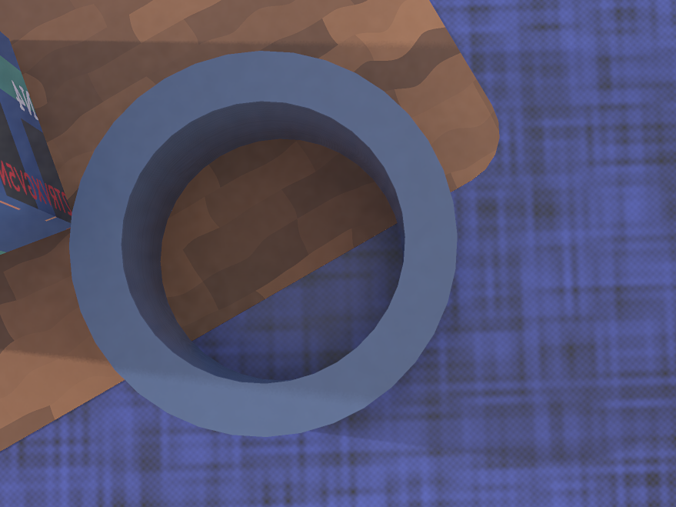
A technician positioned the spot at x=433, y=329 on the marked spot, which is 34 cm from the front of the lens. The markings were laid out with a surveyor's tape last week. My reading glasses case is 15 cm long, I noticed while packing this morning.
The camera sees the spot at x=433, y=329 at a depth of 34 cm.
